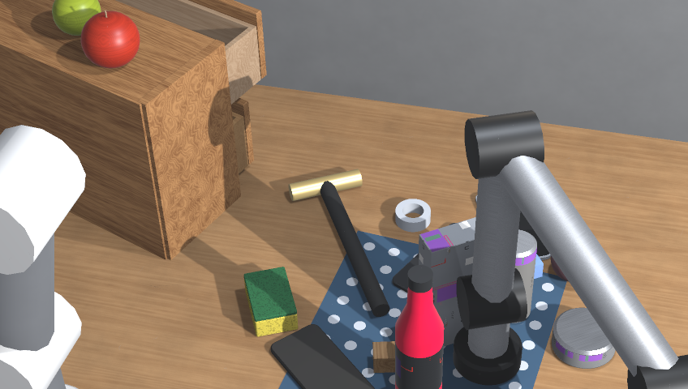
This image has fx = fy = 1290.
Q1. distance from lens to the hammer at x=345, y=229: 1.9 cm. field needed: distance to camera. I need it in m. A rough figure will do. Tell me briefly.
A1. That 1.9 cm doesn't fit this picture. I'd estimate 1.9 m.

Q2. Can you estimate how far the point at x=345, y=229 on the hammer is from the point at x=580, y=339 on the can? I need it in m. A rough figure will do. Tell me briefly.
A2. About 0.4 m apart.

